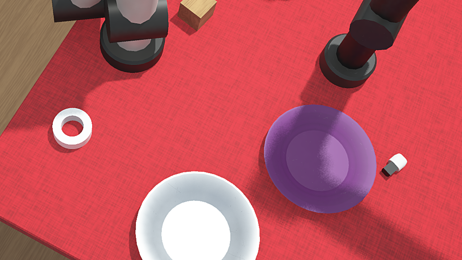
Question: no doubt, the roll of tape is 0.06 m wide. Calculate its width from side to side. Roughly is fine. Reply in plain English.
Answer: 0.06 m

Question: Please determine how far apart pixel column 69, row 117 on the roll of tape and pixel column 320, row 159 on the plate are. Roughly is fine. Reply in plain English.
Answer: 0.4 m

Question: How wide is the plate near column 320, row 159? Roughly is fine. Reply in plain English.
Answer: 0.18 m

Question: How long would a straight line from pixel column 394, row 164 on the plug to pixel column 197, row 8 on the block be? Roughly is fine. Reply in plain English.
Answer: It comes to 0.4 m.

